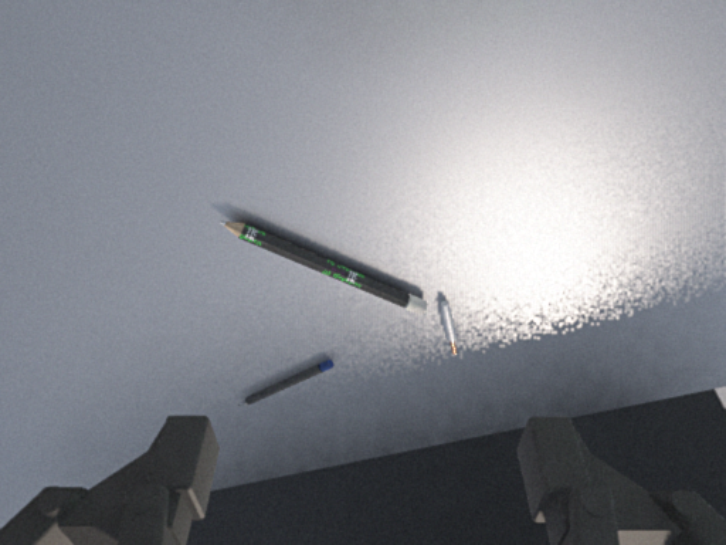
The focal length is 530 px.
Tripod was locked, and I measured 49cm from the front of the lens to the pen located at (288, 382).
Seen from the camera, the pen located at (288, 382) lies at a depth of 49cm.
